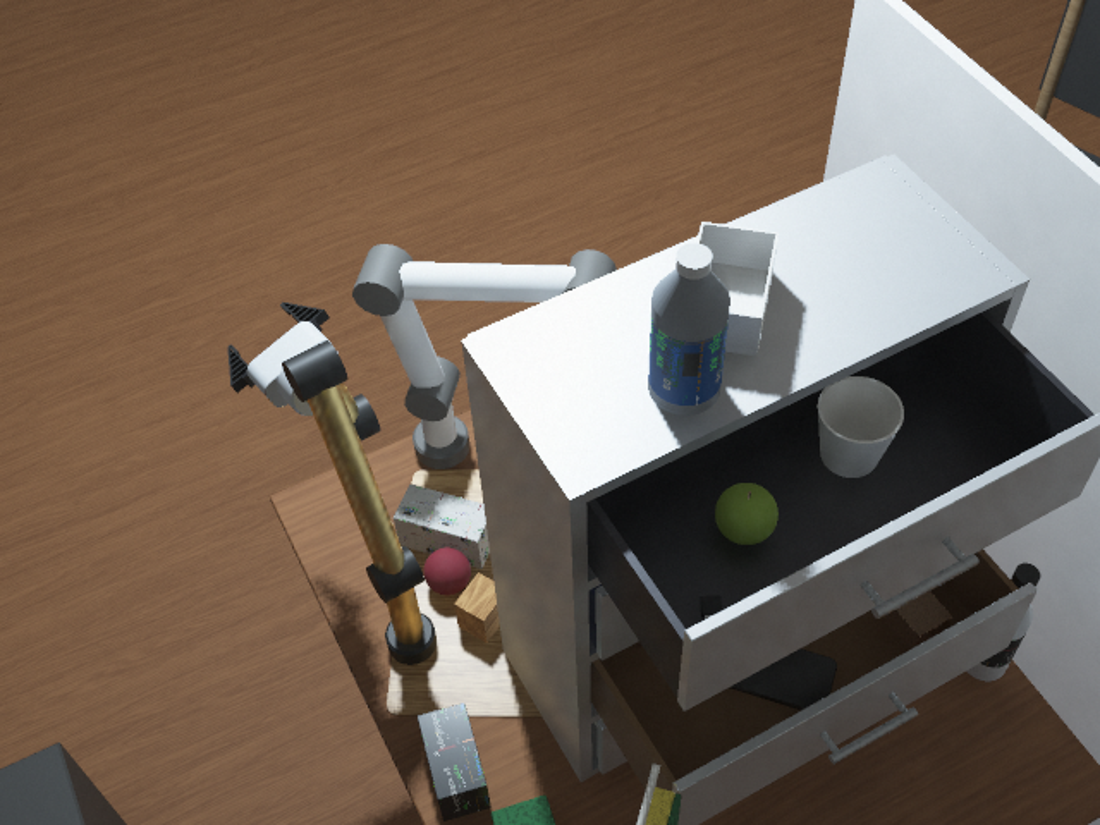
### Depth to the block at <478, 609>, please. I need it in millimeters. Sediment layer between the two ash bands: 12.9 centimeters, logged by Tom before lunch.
1758

